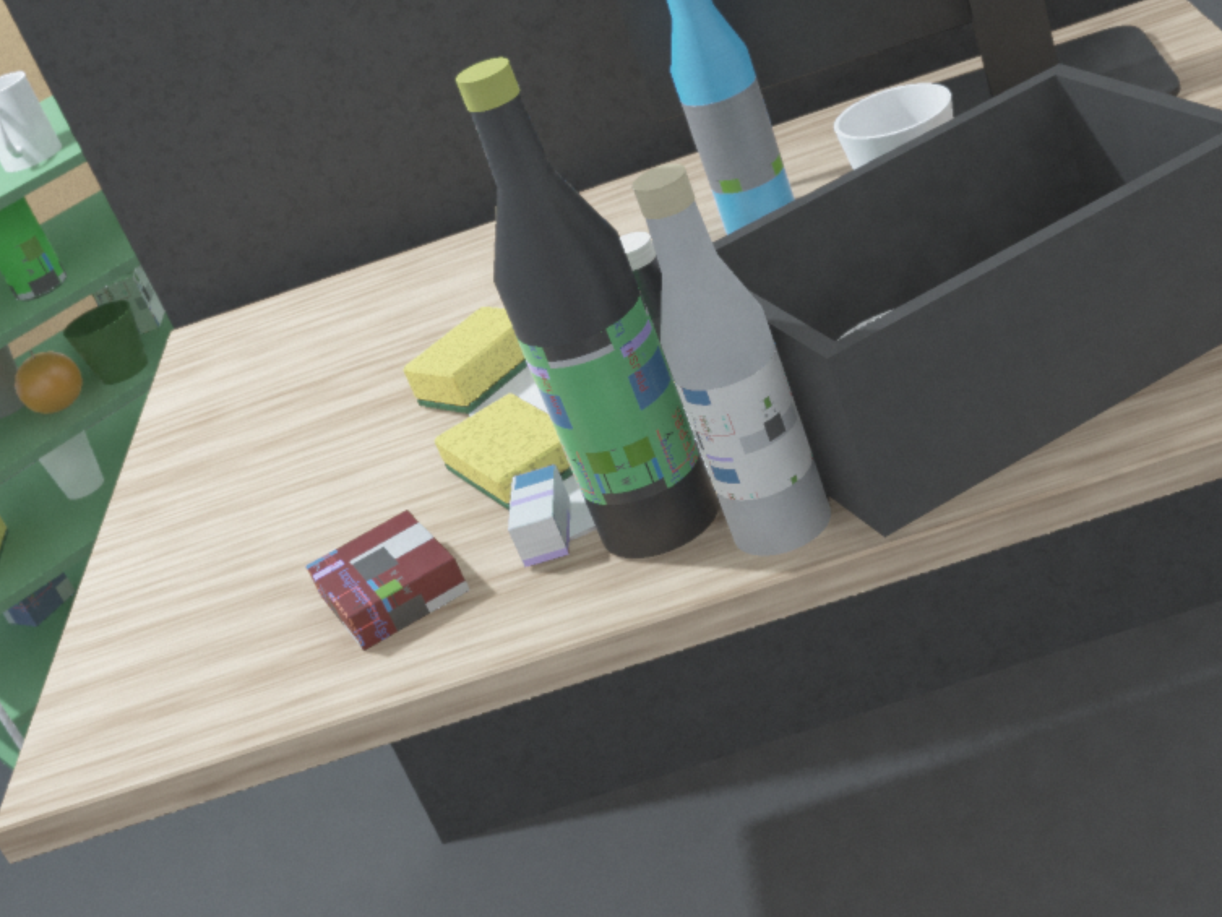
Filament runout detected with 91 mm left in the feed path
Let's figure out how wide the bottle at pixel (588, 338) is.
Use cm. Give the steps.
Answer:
Depth ≈ 106.3 cm
Edges: (513, 330), (636, 284)
Size in the image = √((636 − 513)² + (330 − 284)²) = 131 px
Focal length ≈ 1890 px
Real size = depth × size in the image / focal length = 106.3 × 131 / 1890 = 7.4 cm
